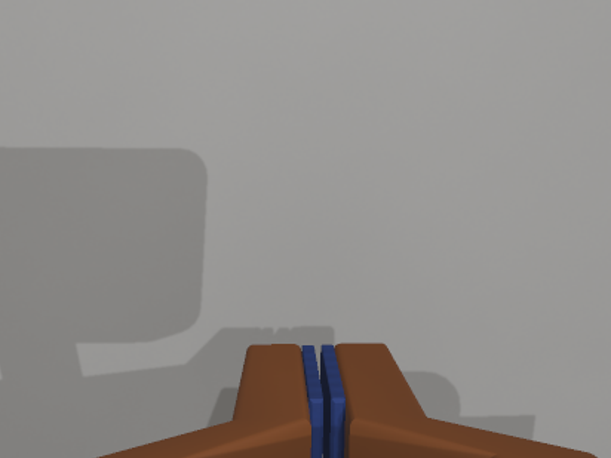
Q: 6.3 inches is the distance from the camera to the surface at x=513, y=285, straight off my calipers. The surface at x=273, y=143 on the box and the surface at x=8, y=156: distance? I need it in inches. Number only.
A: 2.1
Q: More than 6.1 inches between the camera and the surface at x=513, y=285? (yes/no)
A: yes
